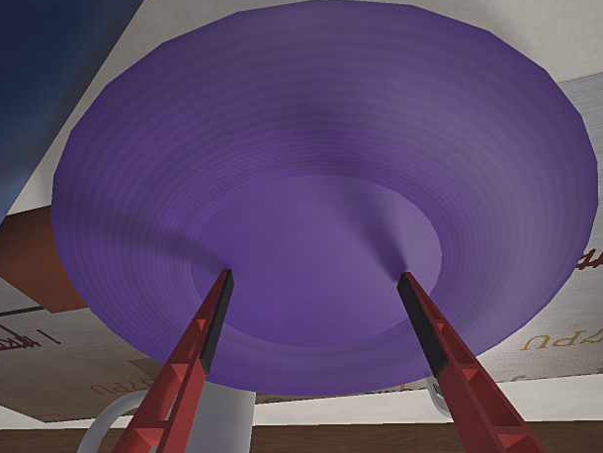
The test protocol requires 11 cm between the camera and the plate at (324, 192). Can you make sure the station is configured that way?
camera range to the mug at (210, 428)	16 cm.
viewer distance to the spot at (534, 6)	6.5 cm.
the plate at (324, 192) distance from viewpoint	9.3 cm.
